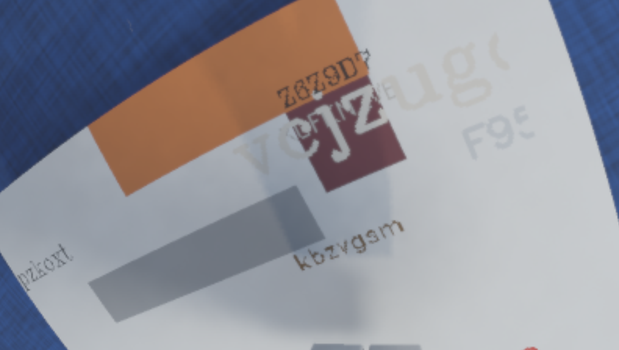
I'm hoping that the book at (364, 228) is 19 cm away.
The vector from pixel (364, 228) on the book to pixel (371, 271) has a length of 1 cm.
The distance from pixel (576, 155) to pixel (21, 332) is 19 cm.
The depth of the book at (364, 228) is 10 cm.
